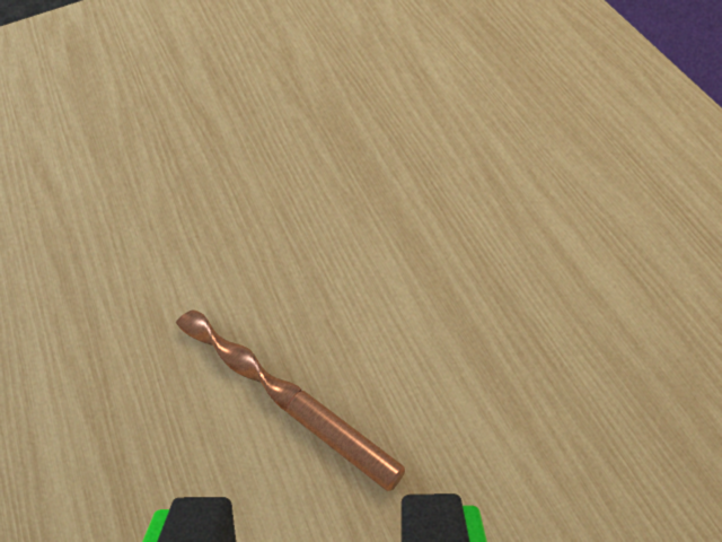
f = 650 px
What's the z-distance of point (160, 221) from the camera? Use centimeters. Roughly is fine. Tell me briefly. The range from the camera to point (160, 221) is 32 centimetres.
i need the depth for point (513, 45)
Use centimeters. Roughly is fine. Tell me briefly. Measured from the camera, point (513, 45) is 37 centimetres away.
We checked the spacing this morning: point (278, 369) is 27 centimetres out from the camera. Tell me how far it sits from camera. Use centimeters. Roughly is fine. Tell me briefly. The camera is separated from point (278, 369) by 27 centimetres.
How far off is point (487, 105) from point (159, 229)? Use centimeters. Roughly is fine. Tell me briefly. The vector from point (159, 229) to point (487, 105) has a length of 18 centimetres.
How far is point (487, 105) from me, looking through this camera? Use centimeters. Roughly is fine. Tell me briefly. The distance between the lens and point (487, 105) is 34 centimetres.
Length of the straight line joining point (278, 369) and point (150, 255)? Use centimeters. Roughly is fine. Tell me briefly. Measured point to point, point (278, 369) and point (150, 255) are 9 centimetres apart.
